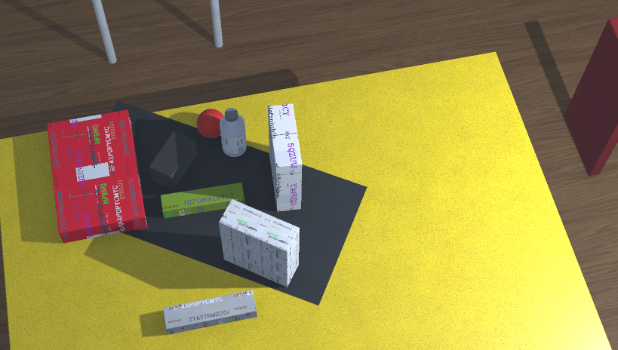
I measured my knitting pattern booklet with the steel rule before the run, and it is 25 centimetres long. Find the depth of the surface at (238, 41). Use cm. The distance between the lens and the surface at (238, 41) is 347 centimetres.
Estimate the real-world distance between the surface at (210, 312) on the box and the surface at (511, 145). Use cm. Taking depth into account, the surface at (210, 312) on the box and the surface at (511, 145) are 83 centimetres apart.
